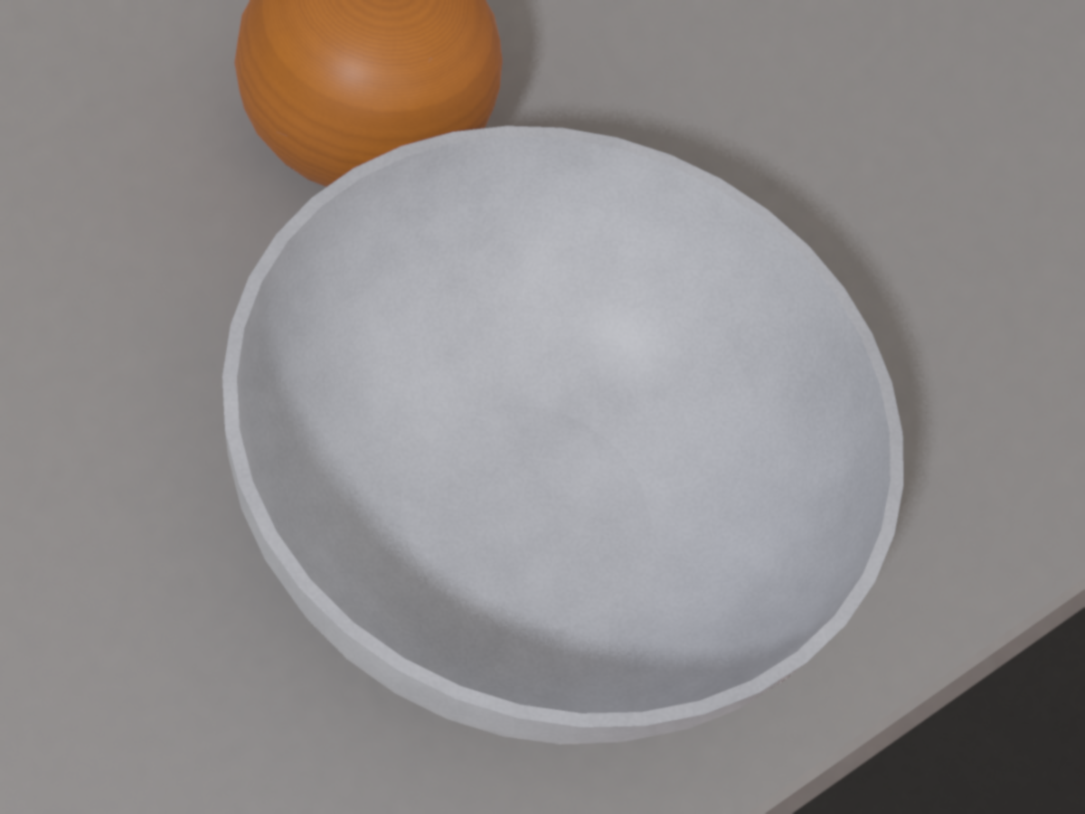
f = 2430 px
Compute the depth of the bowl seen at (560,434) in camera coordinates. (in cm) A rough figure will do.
58 cm
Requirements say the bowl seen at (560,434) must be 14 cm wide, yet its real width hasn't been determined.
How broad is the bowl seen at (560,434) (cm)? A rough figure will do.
15 cm
